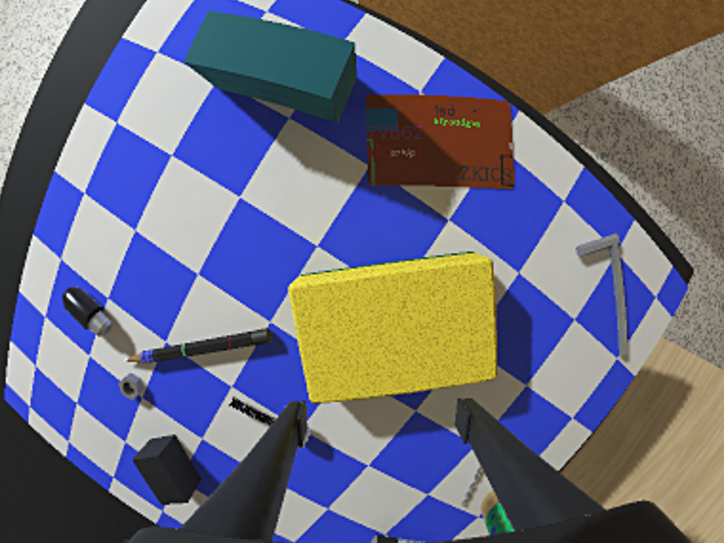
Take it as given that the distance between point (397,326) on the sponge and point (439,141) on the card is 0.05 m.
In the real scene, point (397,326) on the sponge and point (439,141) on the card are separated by 0.05 m, point to point.
